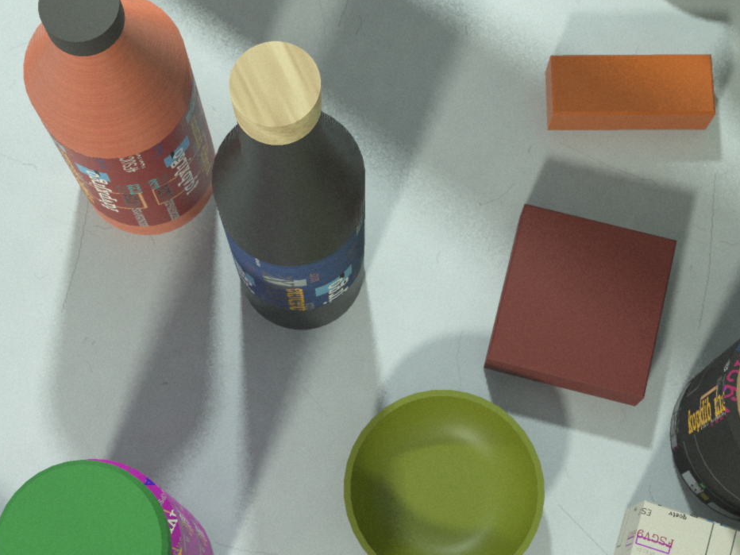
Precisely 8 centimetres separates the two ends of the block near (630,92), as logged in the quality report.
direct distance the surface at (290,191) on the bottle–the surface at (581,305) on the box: 20 centimetres.
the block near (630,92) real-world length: 8 centimetres.
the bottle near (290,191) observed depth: 51 centimetres.
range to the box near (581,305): 65 centimetres.
